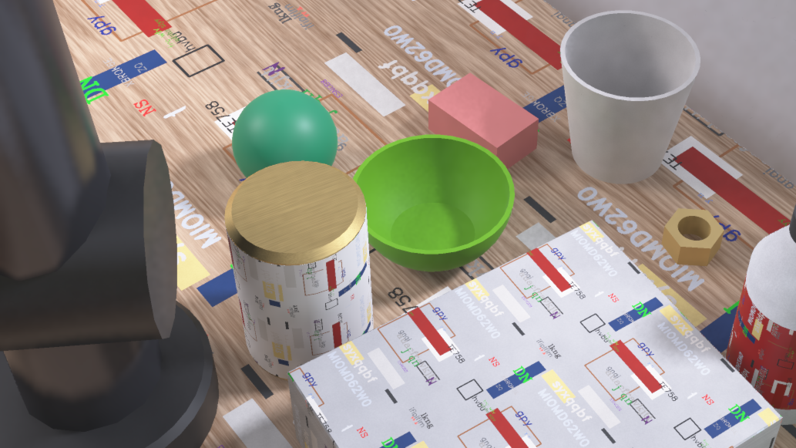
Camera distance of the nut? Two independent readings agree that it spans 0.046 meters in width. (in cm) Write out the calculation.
Actual span = 4.6 cm (your figure)
Endpoints: (662, 235), (721, 239)
Span in pixels = √((721 − 662)² + (239 − 235)²) = 59 px
Focal length ≈ 1270 px
Depth = focal length × actual span / span in pixels = 1270 × 4.6 / 59 = 99.0 cm
